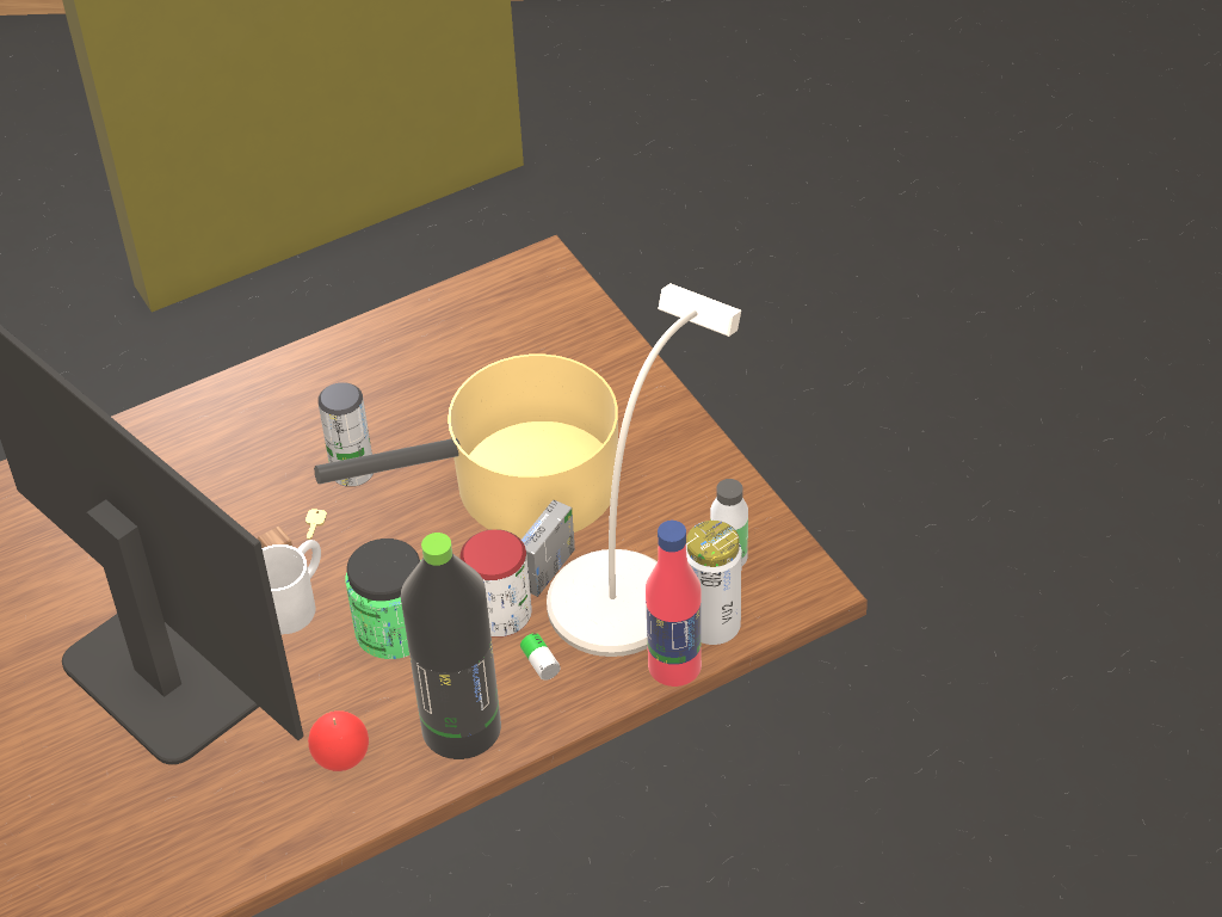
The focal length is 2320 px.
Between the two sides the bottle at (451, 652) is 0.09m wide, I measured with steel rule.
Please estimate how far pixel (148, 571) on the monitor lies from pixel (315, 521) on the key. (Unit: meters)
Approx. 0.36m.
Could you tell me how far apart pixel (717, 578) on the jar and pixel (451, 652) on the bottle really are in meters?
Approx. 0.34m.
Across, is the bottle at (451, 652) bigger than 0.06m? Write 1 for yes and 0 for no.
1
